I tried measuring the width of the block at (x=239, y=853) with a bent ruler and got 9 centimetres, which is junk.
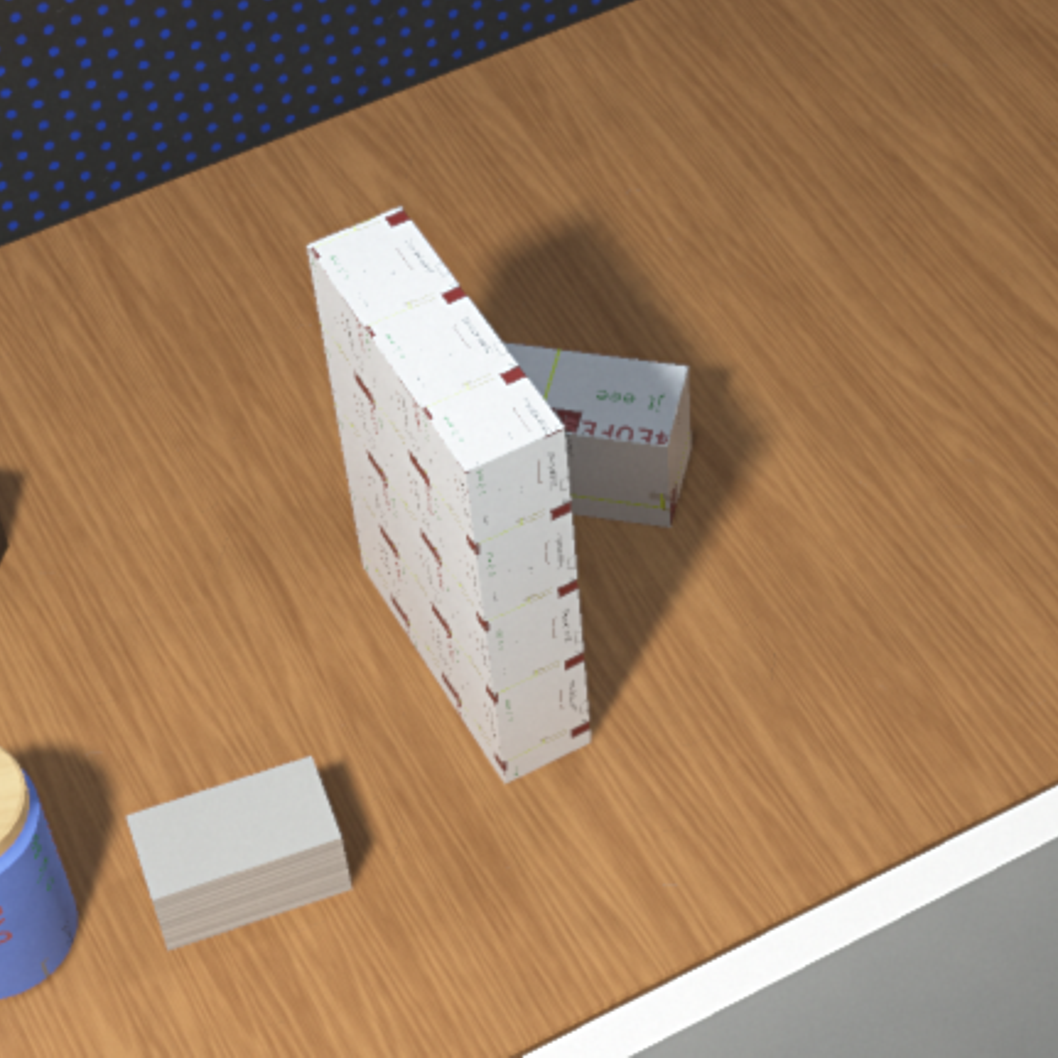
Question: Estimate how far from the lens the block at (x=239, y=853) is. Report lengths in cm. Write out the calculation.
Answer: Real span ≈ 10.4 cm
Edge pixels: (148, 882), (335, 820)
Span in pixels = √((335 − 148)² + (882 − 820)²) = 197 px
Focal length ≈ 2900 px
Depth = focal length × real span / span in pixels = 2900 × 10.4 / 197 = 153.1 cm
